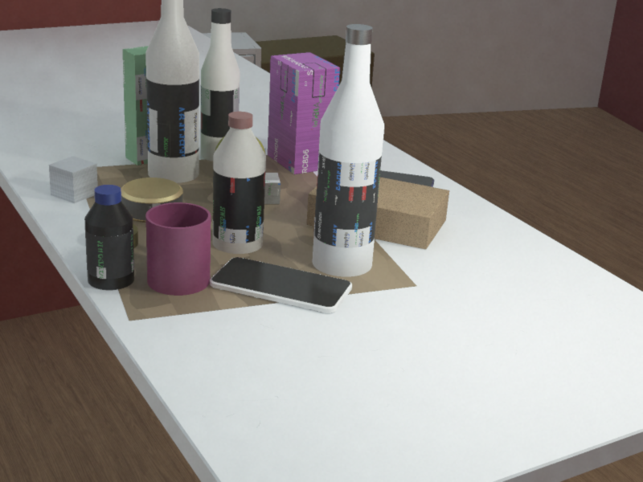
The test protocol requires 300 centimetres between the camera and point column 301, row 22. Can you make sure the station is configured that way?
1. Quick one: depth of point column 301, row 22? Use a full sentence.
Seen from the camera, point column 301, row 22 lies at a depth of 391.2 centimetres.
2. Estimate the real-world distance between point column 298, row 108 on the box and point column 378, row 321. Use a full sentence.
In the real scene, point column 298, row 108 on the box and point column 378, row 321 are separated by 46.6 centimetres, point to point.
